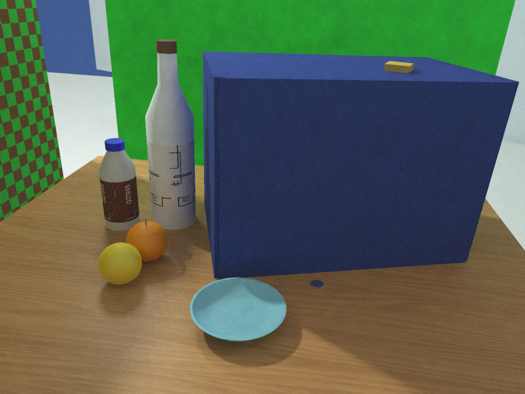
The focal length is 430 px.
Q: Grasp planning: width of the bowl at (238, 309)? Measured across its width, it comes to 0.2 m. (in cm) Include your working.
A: Real size = 20.0 cm (your figure)
No estimate is needed, so the answer is 20.0 cm.
